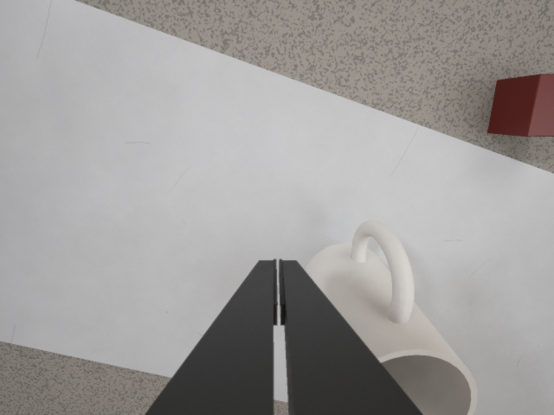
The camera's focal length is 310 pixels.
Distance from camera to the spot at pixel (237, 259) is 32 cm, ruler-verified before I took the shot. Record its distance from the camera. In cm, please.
32 cm
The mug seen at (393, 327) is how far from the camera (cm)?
19.5 cm
